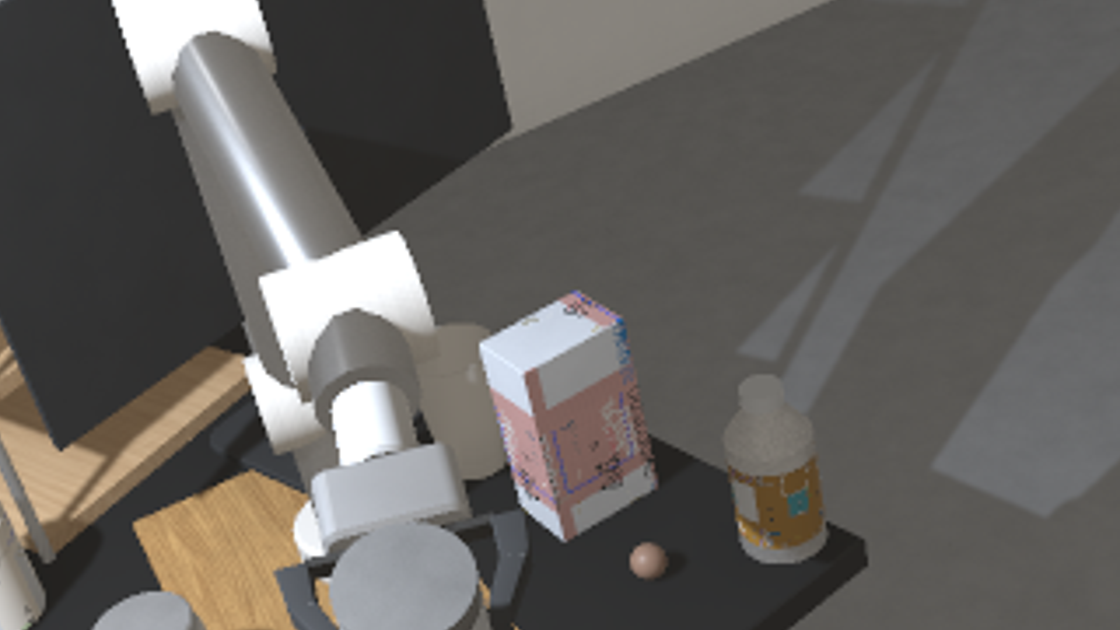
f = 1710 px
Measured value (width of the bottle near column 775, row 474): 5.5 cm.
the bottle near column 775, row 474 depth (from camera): 109.6 cm
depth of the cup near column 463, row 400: 125.3 cm
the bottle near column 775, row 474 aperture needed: 5.5 cm
